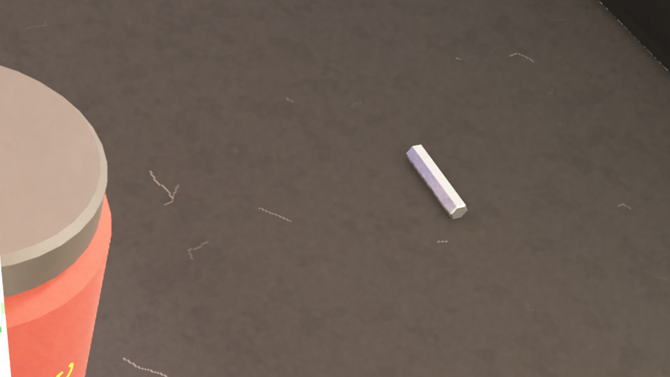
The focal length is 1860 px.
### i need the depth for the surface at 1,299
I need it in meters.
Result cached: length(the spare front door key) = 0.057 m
The depth is 0.318 m.

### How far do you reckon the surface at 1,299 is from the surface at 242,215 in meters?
Somewhere around 0.303 m.

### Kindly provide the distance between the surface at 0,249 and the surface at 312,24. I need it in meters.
Somewhere around 0.291 m.

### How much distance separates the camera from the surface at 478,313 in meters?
Approximately 0.61 m.

